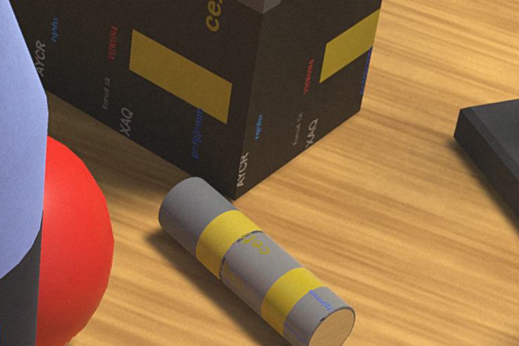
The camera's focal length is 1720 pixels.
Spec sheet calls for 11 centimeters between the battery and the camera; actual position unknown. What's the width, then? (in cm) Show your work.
Distance from the camera ≈ 47.5 cm
Edges: (234, 292), (276, 243)
Span in the image = √((276 − 234)² + (292 − 243)²) = 65 px
Real span = distance from the camera × span in the image ÷ focal length = 47.5 × 65 ÷ 1720 = 1.8 cm
